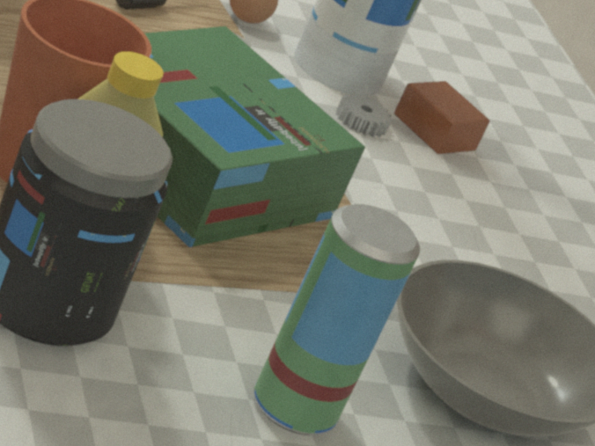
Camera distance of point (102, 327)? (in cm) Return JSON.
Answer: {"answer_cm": 109.3}
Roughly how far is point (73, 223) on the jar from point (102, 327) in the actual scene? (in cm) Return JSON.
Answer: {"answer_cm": 8.3}
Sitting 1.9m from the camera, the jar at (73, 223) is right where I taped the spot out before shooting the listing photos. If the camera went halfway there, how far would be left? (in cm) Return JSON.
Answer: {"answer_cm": 95}
